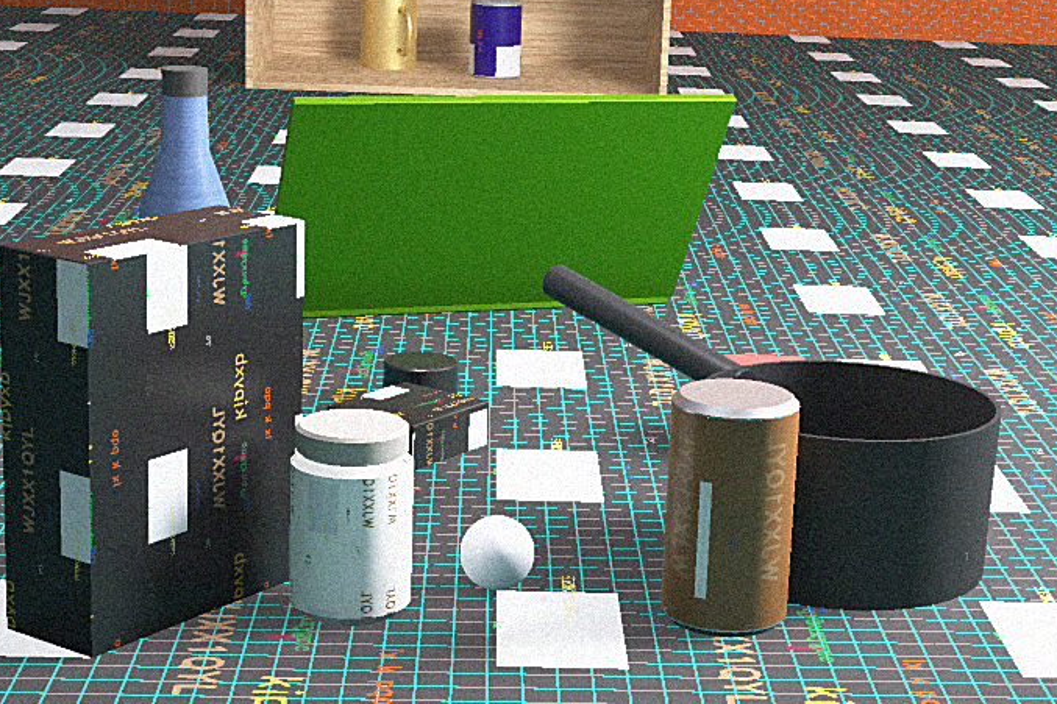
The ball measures 38 millimeters across.
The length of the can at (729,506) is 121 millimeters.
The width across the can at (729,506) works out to 59 millimeters.
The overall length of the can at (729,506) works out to 121 millimeters.
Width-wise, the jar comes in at 56 millimeters.
